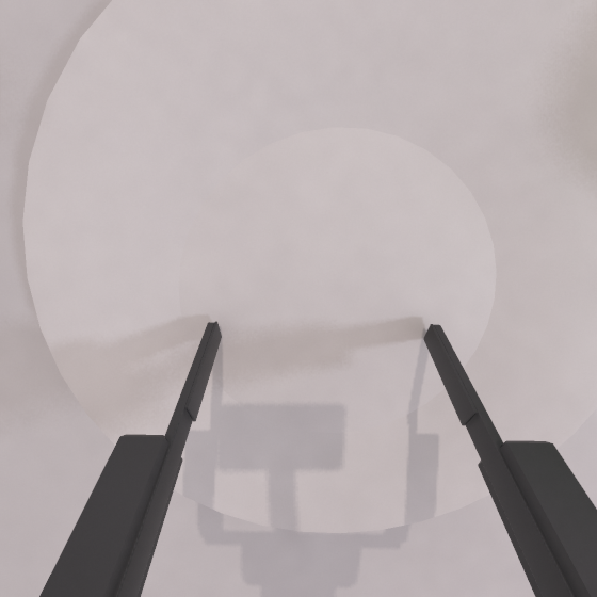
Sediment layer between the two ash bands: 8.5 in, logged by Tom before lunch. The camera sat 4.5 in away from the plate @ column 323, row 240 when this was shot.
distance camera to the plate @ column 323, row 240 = 4.5 in
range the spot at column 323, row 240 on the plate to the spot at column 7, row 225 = 5.6 in
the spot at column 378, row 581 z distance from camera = 7.3 in
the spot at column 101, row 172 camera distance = 3.9 in
